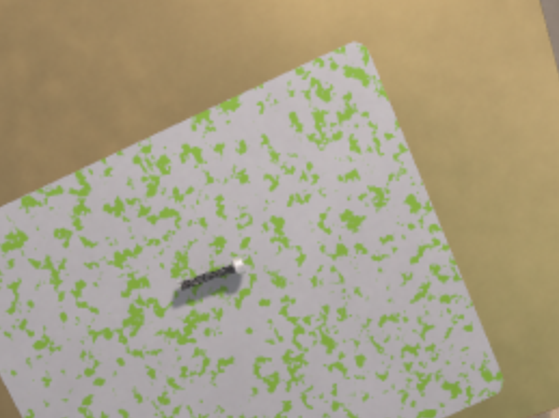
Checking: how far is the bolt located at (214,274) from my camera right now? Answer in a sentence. The camera is 46.4 centimetres from the bolt located at (214,274).
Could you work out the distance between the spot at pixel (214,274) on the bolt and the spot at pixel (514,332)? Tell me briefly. Roughly 23 centimetres in a straight line.
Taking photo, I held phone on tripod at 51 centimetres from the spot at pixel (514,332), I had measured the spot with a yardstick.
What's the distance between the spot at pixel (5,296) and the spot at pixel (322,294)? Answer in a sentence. It comes to 23.2 centimetres.
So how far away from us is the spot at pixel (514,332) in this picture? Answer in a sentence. It's 51 centimetres, as stated.
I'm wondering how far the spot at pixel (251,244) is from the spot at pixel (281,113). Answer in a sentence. I get 9.6 centimetres.
